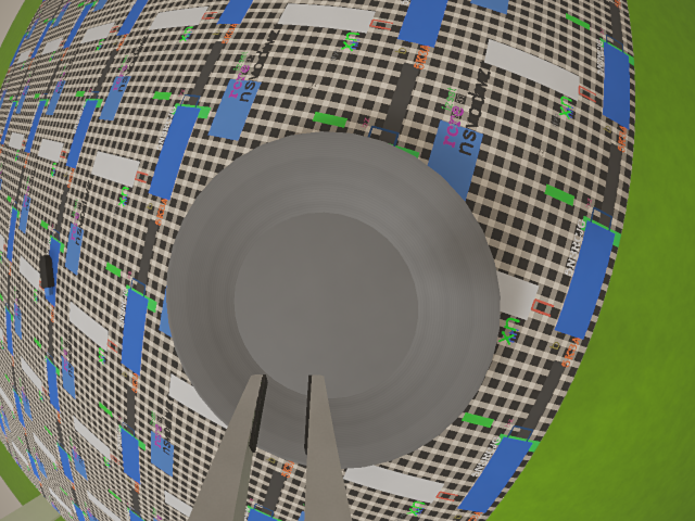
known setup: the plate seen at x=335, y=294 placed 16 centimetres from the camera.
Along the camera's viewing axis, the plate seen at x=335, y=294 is 16 centimetres out.
